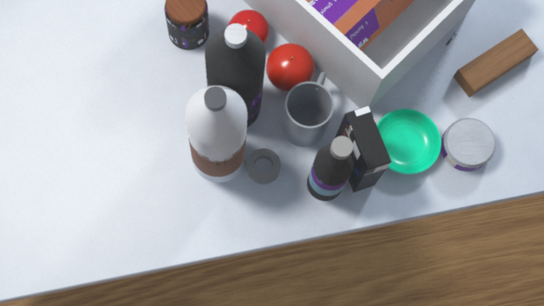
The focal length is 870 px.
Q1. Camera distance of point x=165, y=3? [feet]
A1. about 4.5 feet

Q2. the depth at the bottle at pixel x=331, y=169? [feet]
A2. about 4.2 feet

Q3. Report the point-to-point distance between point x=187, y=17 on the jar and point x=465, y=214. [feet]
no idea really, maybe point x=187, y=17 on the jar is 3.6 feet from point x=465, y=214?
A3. about 3.4 feet

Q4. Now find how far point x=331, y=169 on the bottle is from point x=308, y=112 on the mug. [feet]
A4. about 0.7 feet

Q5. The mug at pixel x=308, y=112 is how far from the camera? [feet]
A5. about 4.8 feet

